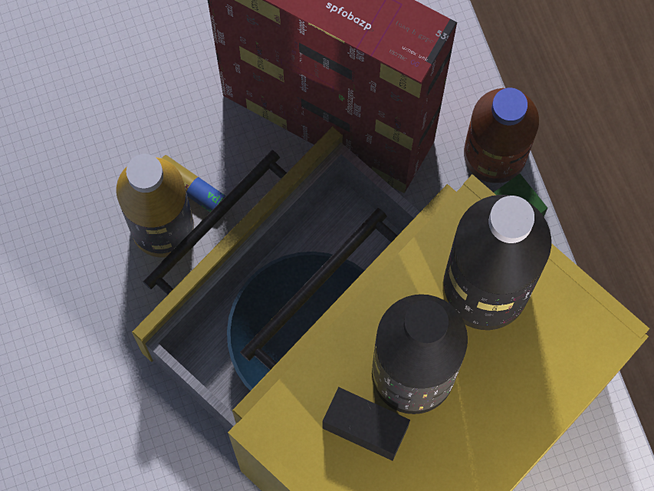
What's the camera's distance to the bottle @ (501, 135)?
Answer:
156 cm
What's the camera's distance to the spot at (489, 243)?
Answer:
124 cm
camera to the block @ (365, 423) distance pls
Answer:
135 cm
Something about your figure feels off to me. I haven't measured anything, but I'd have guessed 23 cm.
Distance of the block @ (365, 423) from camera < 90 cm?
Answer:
no
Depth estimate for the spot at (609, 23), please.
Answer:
238 cm
